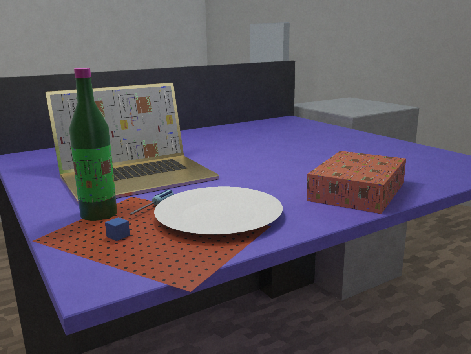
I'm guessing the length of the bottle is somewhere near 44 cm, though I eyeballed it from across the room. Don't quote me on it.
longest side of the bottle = 30 cm
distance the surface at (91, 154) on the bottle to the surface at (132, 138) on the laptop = 41 cm
